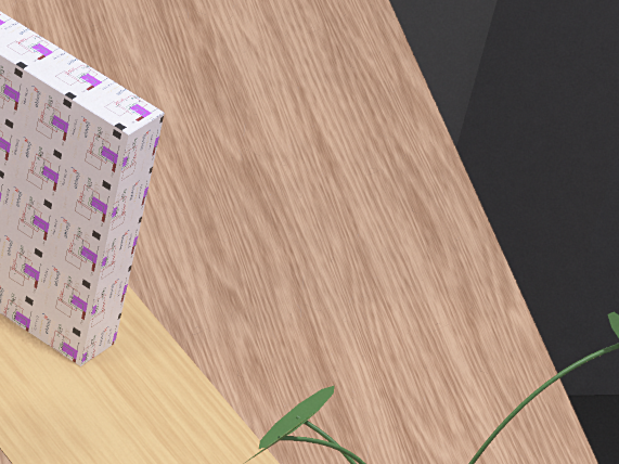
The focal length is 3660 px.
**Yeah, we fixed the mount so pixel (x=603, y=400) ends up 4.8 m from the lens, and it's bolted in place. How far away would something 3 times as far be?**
It works out to 14.4 m.

